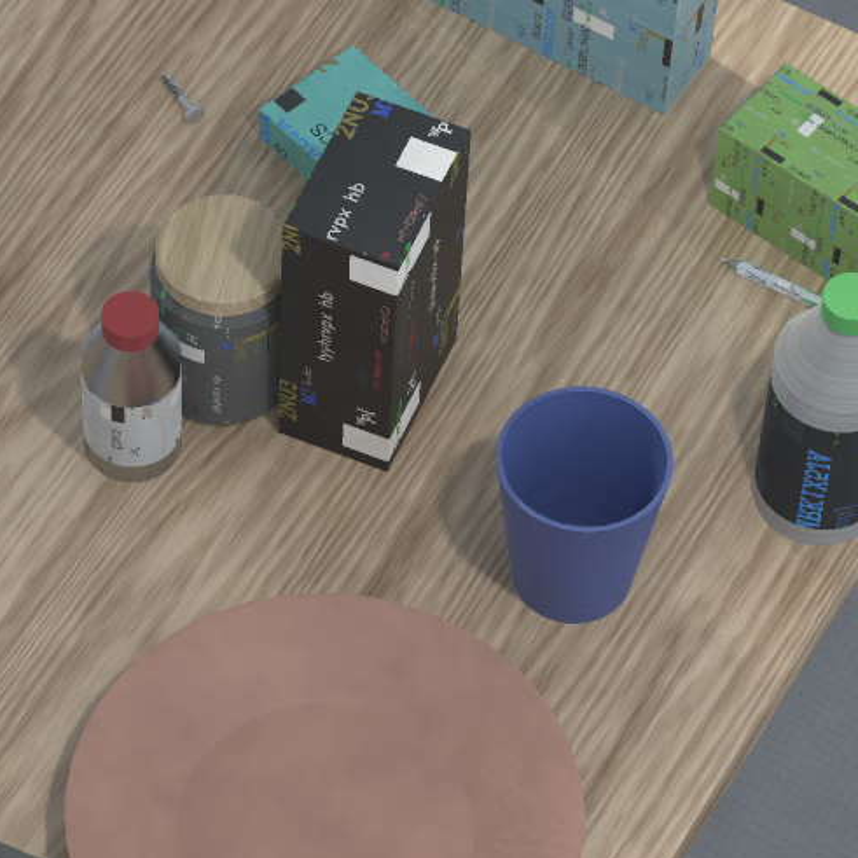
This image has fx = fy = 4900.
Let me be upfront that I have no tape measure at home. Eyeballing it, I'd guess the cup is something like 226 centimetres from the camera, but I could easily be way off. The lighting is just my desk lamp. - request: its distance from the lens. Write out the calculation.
True size ~ 8.1 cm
Edge pixels: (502, 505), (661, 505)
Size in pixels = 661 - 502 = 159 px
Distance = focal length * true size / size in pixels = 4900 * 8.1 / 159 = 249.6 cm
